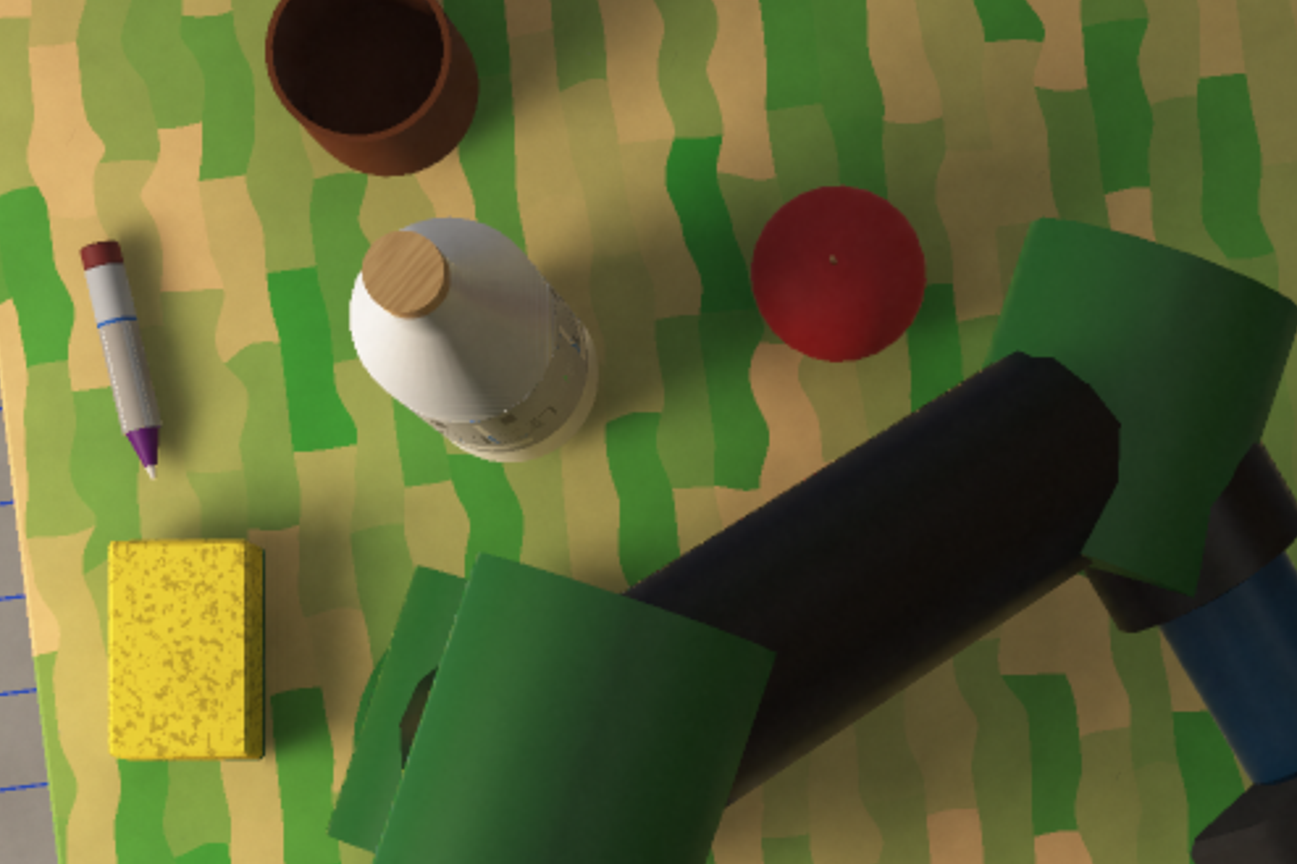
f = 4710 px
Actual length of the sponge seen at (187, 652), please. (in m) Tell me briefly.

Roughly 0.09 m.

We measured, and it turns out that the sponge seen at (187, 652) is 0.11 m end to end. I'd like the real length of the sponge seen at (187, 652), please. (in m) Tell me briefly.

0.11 m.

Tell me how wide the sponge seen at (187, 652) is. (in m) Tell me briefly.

0.08 m

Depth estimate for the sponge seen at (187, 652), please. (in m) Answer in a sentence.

That's 2.37 m.

